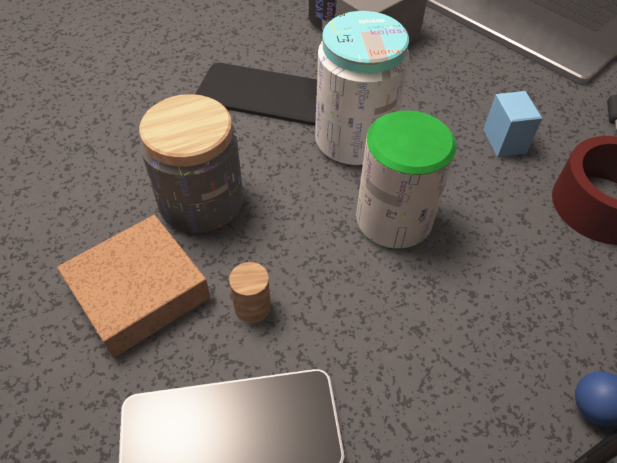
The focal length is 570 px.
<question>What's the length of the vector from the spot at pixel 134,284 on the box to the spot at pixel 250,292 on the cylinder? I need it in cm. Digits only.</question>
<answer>10</answer>
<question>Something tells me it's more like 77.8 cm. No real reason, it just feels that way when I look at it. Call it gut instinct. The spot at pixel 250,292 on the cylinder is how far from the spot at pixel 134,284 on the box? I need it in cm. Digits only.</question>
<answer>10</answer>
